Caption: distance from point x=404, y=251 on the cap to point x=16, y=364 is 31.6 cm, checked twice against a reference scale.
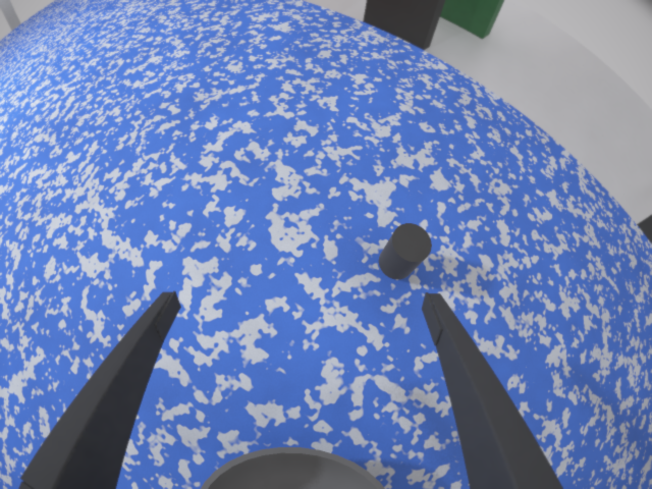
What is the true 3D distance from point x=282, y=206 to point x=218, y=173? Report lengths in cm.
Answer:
6.1 cm
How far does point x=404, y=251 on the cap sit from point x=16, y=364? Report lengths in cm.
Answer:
31.6 cm
